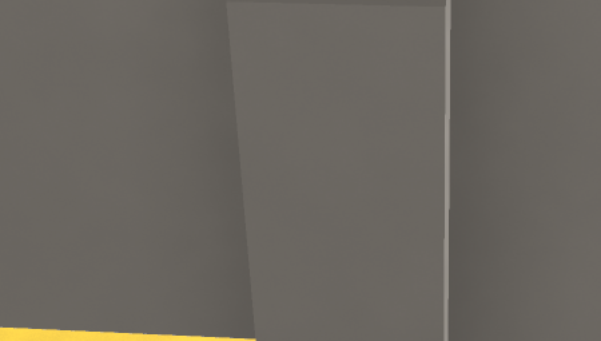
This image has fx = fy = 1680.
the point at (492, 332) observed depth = 51.3 centimetres
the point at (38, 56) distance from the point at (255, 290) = 9 centimetres
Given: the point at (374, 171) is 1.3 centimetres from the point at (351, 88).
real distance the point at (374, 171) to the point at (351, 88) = 1.3 centimetres
